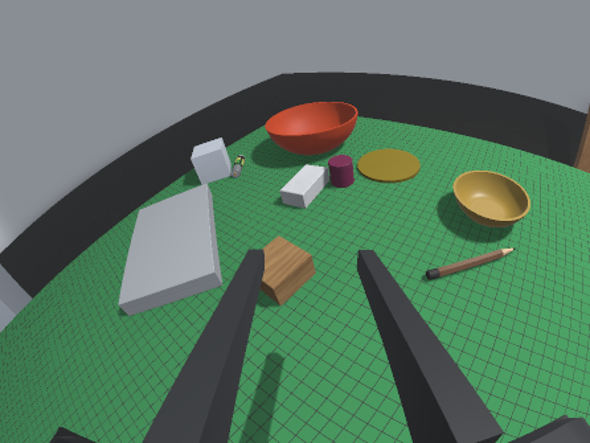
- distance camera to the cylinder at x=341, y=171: 332 mm.
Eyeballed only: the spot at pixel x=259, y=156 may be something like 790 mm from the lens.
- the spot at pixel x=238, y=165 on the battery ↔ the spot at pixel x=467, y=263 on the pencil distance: 340 mm.
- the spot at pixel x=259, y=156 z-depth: 464 mm.
